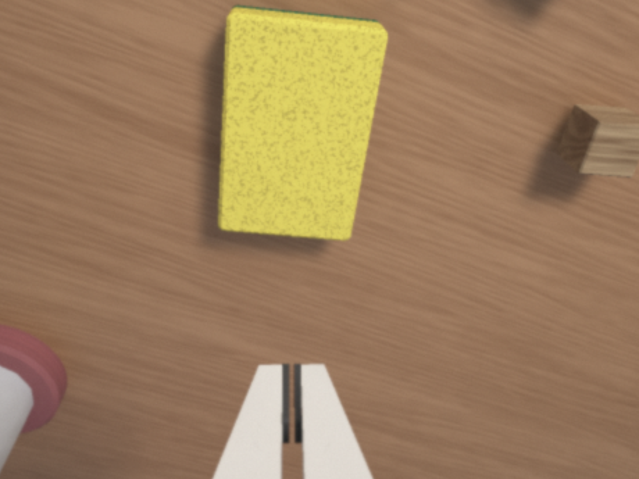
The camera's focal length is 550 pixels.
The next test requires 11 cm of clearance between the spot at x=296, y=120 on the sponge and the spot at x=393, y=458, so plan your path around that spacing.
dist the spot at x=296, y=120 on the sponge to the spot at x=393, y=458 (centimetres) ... 30.2
